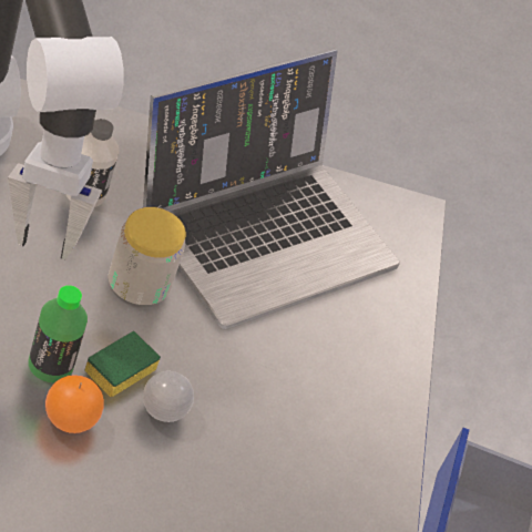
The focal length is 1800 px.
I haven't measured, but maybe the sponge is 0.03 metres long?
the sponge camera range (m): 2.37
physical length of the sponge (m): 0.09
